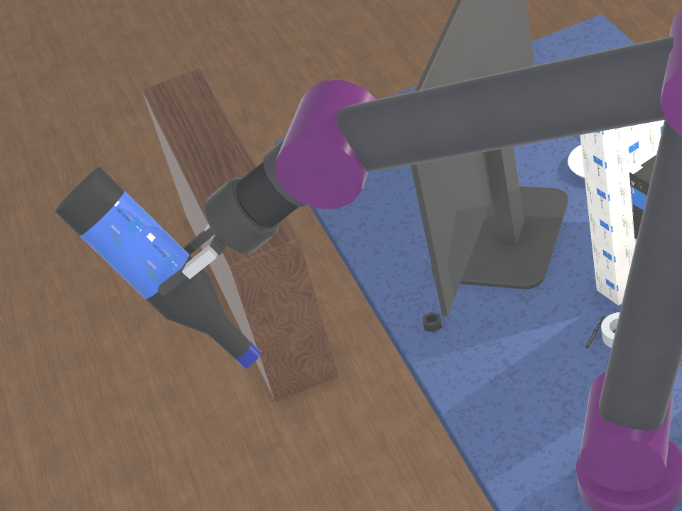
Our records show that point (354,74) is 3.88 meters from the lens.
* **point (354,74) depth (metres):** 3.88
